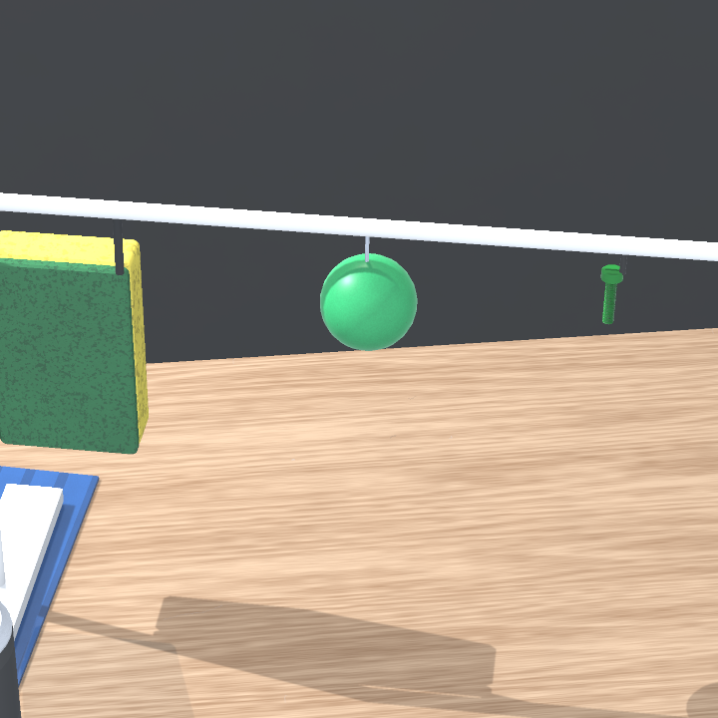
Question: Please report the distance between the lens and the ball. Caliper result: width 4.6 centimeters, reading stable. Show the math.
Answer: Physical size = 4.6 cm (as stated)
Edges: (320, 302), (416, 302)
Size in the image = 416 - 320 = 96 px
Focal length ~ 2280 px
Distance from the camera = focal length * physical size / size in the image = 2280 * 4.6 / 96 = 109.2 cm
